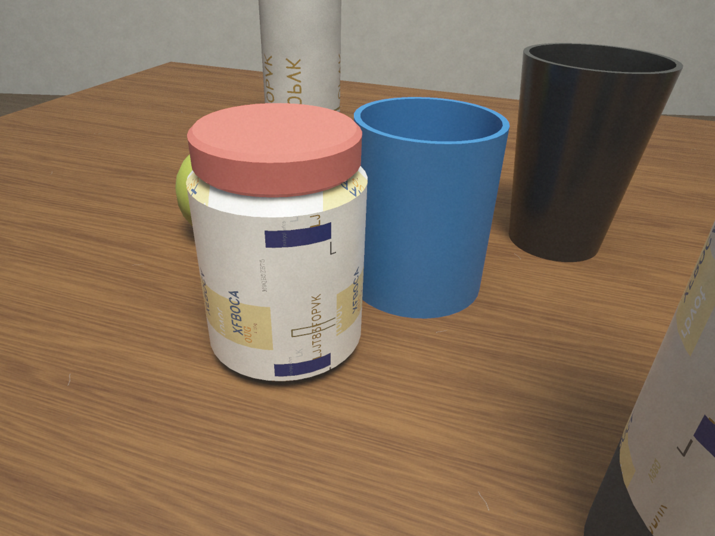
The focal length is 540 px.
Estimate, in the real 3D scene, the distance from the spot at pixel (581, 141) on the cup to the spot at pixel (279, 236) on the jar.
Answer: The straight-line distance between the spot at pixel (581, 141) on the cup and the spot at pixel (279, 236) on the jar is 17.3 cm.
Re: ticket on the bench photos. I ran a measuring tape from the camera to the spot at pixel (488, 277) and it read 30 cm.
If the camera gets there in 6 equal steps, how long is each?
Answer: It works out to 5 cm.
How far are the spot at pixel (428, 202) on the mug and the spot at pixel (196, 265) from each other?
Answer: The straight-line distance between the spot at pixel (428, 202) on the mug and the spot at pixel (196, 265) is 14.2 cm.
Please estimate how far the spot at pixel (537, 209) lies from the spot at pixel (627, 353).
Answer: Measured point to point, the spot at pixel (537, 209) and the spot at pixel (627, 353) are 9.5 cm apart.
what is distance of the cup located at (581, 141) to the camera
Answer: The cup located at (581, 141) has a depth from the camera of 27.2 cm.
